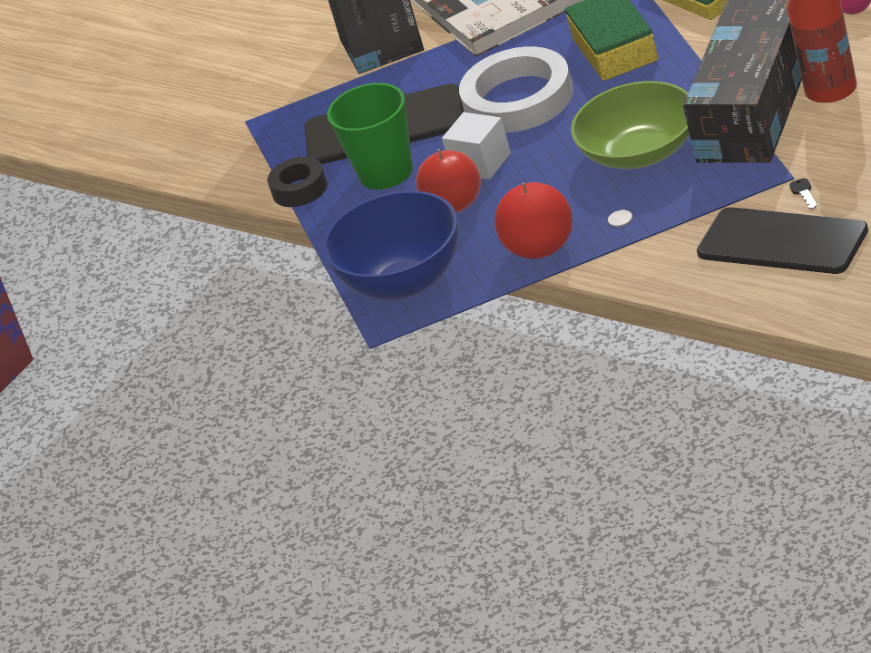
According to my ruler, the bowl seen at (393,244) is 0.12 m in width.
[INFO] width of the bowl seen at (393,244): 0.12 m
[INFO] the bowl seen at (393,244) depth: 3.12 m
